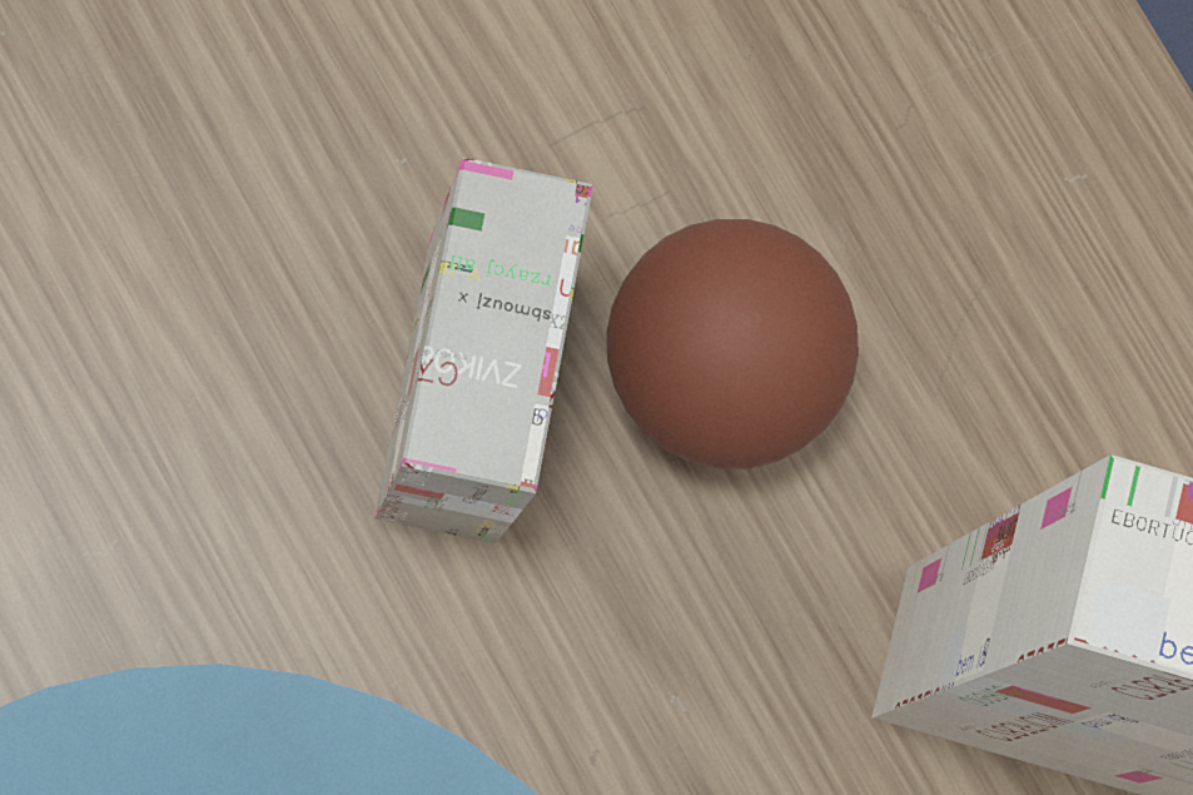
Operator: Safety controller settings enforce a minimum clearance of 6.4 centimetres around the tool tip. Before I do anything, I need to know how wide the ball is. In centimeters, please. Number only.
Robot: 5.5
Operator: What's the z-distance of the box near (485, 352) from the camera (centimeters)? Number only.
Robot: 69.8
